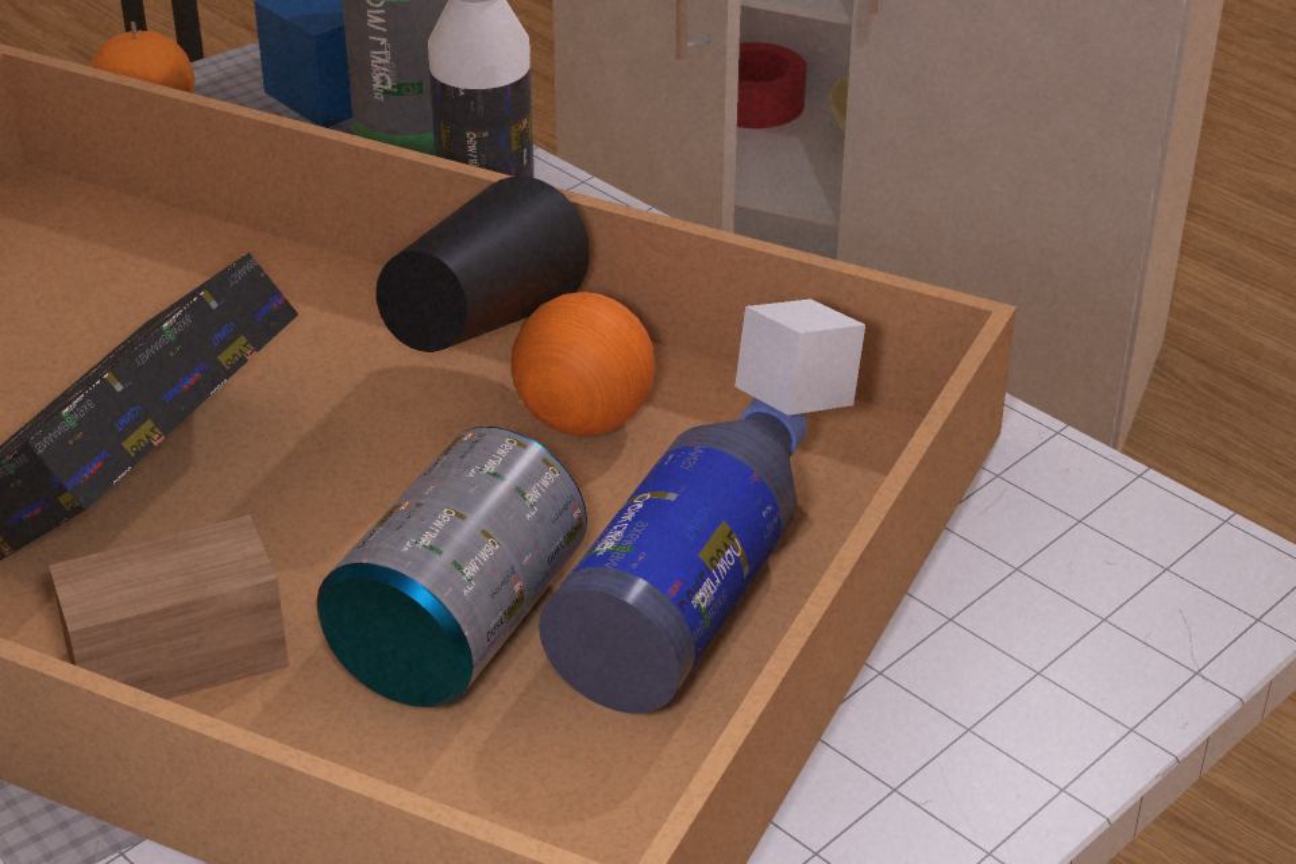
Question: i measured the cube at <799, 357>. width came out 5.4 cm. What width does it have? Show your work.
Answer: Real size ≈ 5.4 cm (your figure)
So the width is 5.4 cm.
